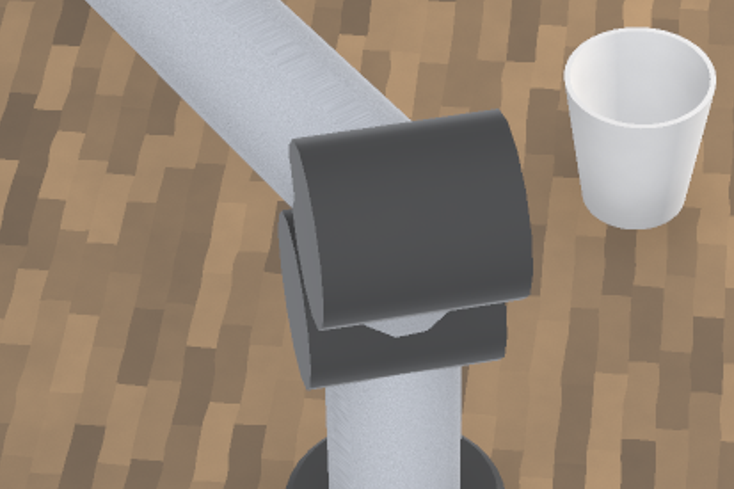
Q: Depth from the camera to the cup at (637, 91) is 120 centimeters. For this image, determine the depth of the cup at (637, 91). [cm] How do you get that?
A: Distance ~ 120.0 cm, as given
So the depth is 120.0 cm.
